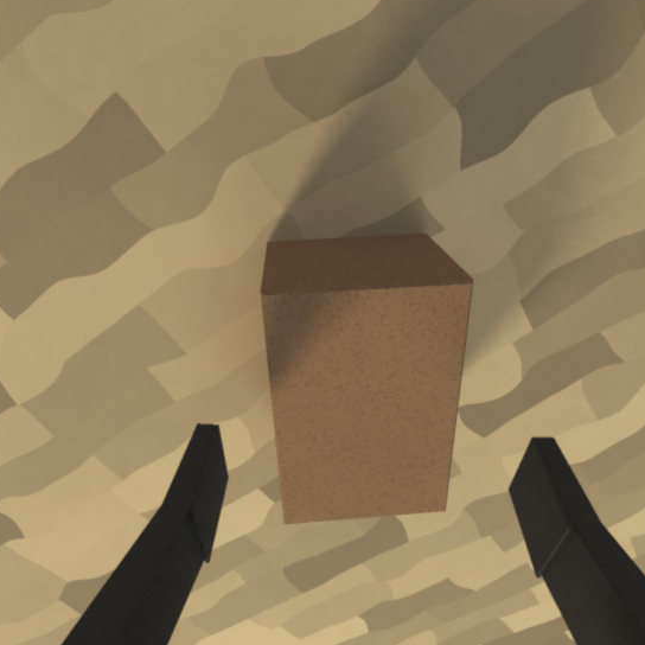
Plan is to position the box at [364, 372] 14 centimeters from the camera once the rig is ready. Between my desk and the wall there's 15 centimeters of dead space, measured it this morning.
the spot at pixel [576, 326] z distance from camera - 18.4 centimeters
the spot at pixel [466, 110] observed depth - 14.6 centimeters
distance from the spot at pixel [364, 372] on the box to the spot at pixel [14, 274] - 12.6 centimeters
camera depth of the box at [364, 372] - 13 centimeters
